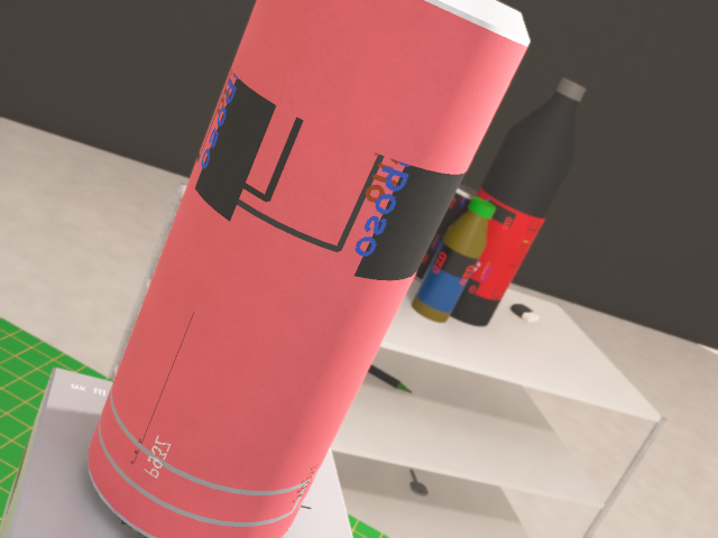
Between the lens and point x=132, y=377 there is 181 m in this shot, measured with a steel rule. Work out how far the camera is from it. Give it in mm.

Roughly 181 millimetres. The 181 m figure must have the wrong number or unit.

